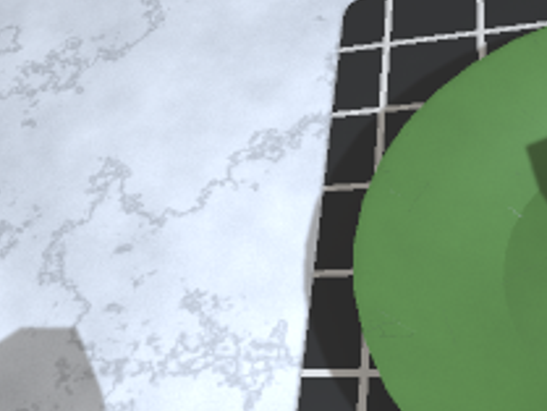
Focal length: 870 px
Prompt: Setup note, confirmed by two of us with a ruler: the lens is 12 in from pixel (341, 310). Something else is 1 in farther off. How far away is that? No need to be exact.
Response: 13 in.

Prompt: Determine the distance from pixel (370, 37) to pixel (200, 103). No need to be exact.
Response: Approx. 3 in.

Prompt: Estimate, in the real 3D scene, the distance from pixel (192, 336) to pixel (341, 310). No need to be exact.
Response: Approx. 2 in.

